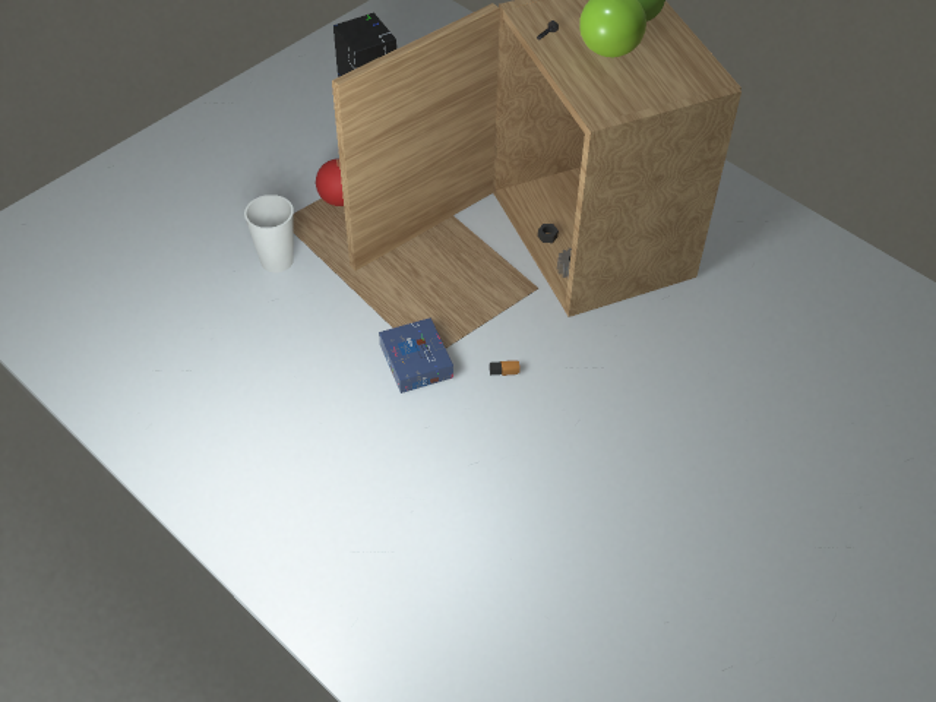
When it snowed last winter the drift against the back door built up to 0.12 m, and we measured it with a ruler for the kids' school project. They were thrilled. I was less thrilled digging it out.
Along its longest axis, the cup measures 0.11 m.
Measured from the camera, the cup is 1.59 m away.
